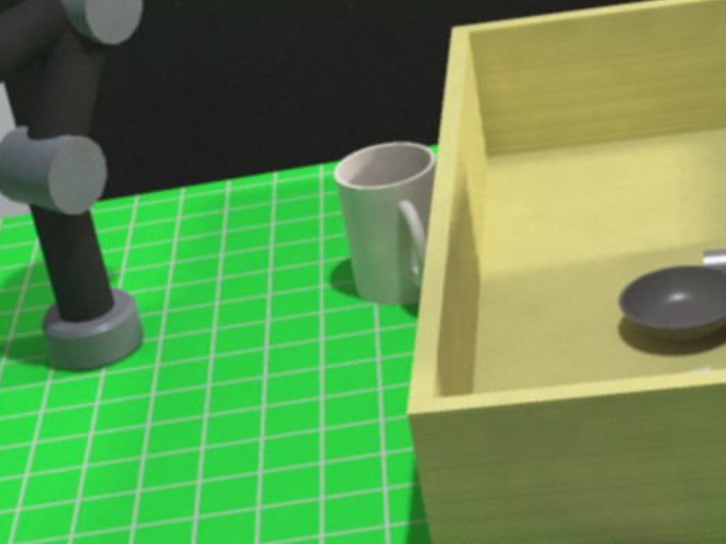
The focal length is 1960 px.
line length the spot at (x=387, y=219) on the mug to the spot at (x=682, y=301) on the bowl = 22.4 centimeters
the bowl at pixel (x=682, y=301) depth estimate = 140.5 centimeters
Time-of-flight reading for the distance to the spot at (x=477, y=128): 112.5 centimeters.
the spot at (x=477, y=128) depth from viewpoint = 112.5 centimeters
